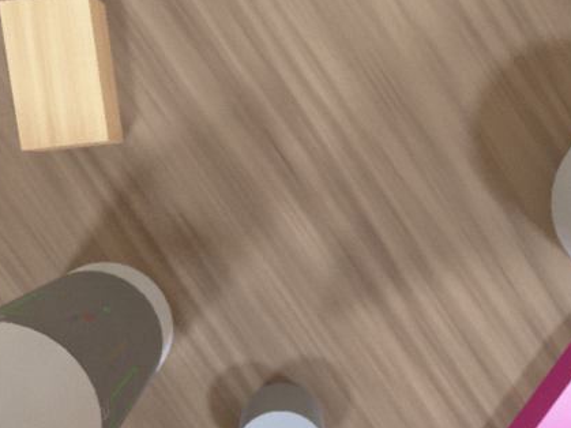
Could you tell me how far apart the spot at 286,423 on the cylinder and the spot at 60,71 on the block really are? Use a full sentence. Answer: The 3D distance between the spot at 286,423 on the cylinder and the spot at 60,71 on the block comes to 12.8 cm.
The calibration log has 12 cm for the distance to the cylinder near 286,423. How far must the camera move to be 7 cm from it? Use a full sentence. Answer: Going by the figure you gave, it's 5 cm.
